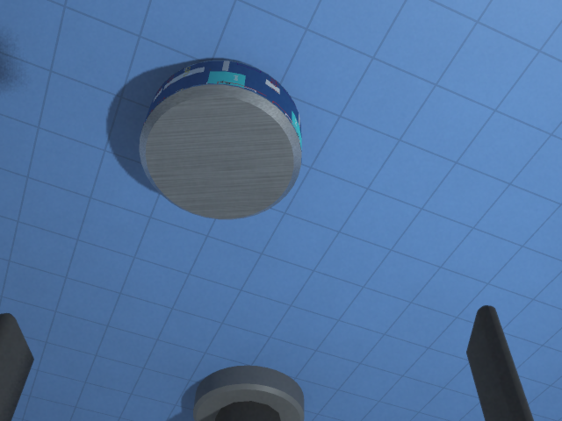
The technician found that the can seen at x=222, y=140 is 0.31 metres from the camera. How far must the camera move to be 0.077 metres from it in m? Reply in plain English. It works out to 0.233 metres.
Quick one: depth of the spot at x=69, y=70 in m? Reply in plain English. The depth is 0.325 metres.
